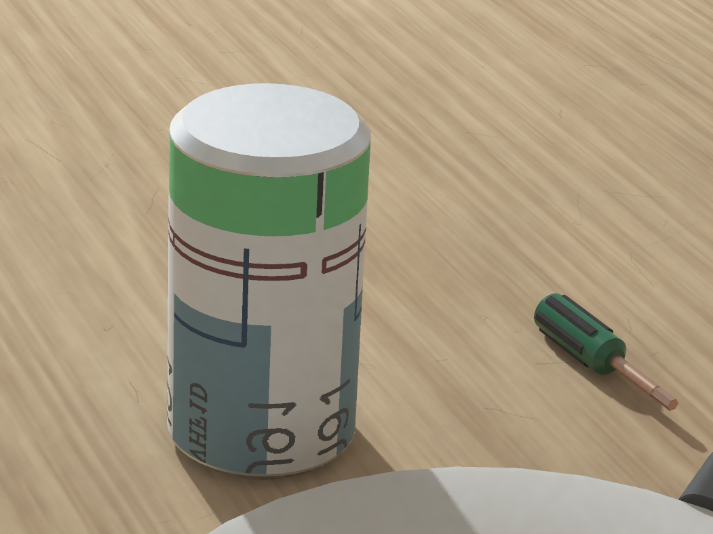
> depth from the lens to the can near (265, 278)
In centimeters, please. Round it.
73 cm
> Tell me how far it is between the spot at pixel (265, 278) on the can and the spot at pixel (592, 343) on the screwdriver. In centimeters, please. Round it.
16 cm
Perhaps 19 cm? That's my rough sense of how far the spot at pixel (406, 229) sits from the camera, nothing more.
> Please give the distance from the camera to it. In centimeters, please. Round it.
94 cm
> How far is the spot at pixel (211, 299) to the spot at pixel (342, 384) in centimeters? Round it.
6 cm
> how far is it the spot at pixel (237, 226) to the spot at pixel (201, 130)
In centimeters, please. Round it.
3 cm
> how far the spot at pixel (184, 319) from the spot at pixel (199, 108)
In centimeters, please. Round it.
7 cm
